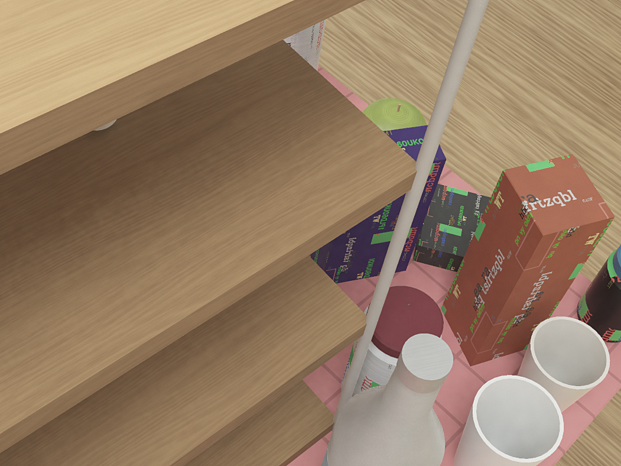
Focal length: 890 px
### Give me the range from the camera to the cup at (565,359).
0.823 m

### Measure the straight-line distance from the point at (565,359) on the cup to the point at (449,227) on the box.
0.179 m

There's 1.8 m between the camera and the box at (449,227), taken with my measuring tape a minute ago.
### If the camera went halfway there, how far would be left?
0.9 m

